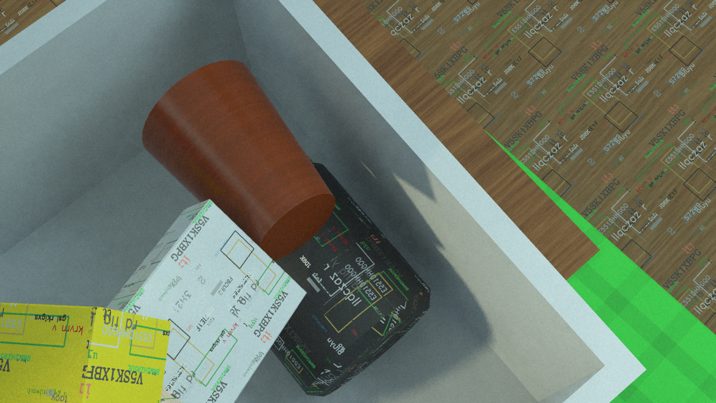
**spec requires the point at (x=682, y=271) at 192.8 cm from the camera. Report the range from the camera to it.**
The distance between the lens and the point at (x=682, y=271) is 146.4 cm.

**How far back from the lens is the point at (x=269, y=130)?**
The point at (x=269, y=130) sits 46.8 cm from the camera.

